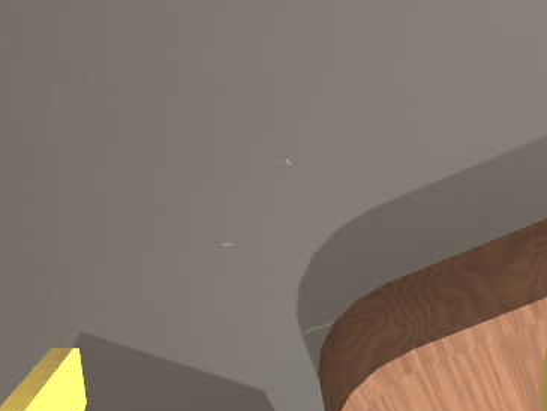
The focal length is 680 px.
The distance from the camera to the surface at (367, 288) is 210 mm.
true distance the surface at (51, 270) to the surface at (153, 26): 77 mm
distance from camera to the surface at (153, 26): 171 mm
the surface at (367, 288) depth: 210 mm
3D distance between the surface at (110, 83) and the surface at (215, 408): 113 mm
